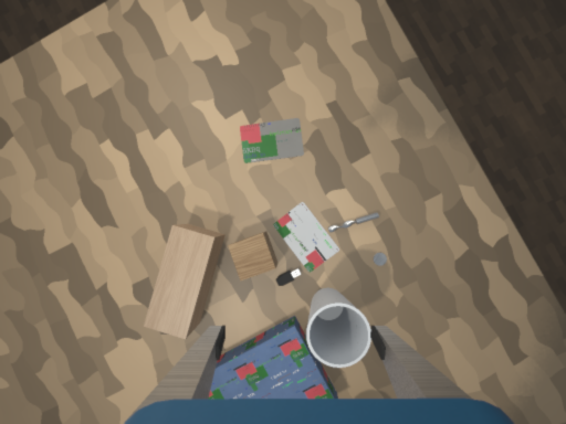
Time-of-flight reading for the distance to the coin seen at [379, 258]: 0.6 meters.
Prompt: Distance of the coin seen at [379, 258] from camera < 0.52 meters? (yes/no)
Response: no

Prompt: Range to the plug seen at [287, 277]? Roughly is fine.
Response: 0.6 meters.

